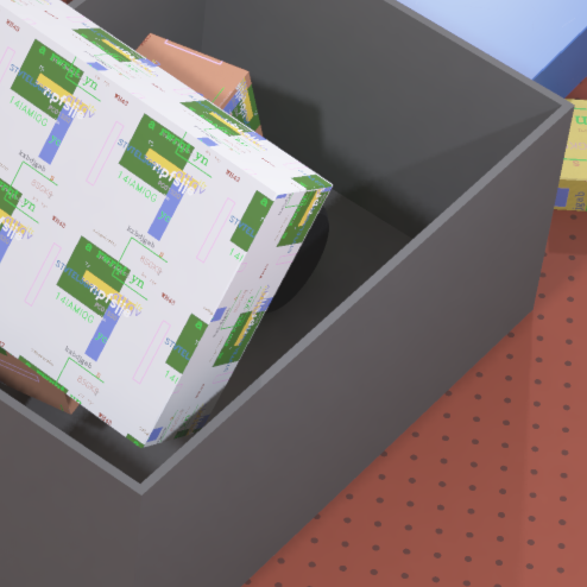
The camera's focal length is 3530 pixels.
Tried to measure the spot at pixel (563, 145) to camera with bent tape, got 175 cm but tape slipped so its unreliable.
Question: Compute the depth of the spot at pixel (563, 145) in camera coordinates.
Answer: The z-distance from the camera to the spot at pixel (563, 145) is 199 cm.

